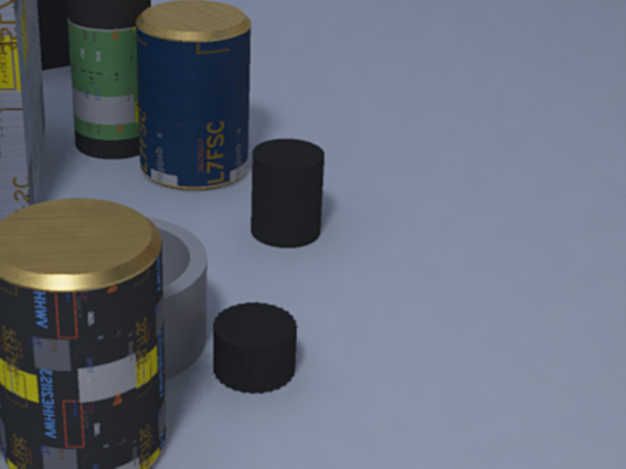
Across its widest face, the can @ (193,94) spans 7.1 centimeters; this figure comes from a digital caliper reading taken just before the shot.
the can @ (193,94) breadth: 7.1 centimeters
